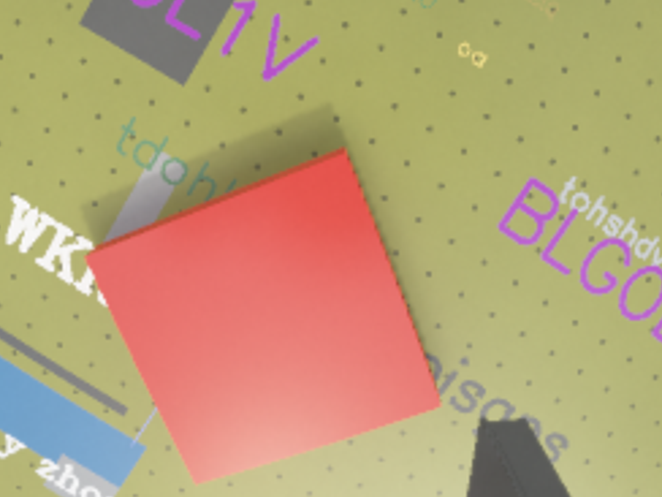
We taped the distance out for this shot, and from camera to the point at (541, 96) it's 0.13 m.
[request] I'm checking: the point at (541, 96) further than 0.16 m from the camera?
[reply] no
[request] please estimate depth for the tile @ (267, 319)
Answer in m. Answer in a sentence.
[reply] Measured from the camera, the tile @ (267, 319) is 0.134 m away.
